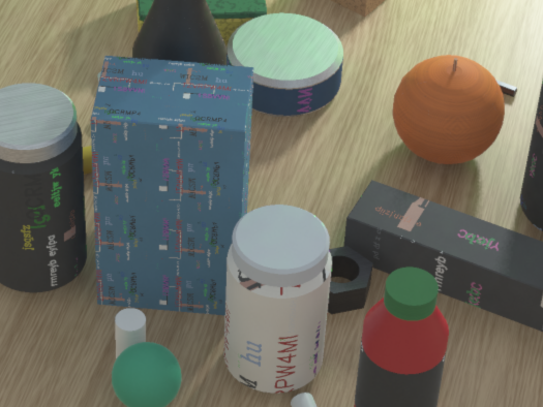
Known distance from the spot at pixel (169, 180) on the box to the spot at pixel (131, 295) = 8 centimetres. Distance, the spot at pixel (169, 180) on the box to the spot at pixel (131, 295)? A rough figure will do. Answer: 8 centimetres
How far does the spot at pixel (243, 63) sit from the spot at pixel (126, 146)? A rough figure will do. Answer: around 18 centimetres
